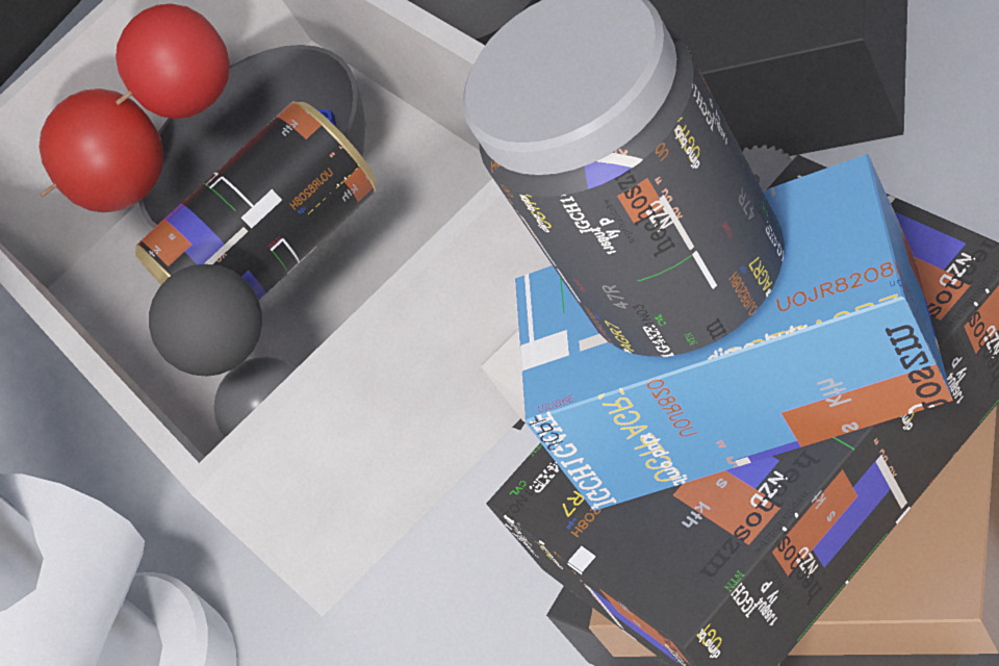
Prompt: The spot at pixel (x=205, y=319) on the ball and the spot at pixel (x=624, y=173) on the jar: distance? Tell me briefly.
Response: The distance is about 38.7 centimeters.

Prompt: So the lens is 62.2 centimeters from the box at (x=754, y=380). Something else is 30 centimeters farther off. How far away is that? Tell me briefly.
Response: That would be 92.2 centimeters.

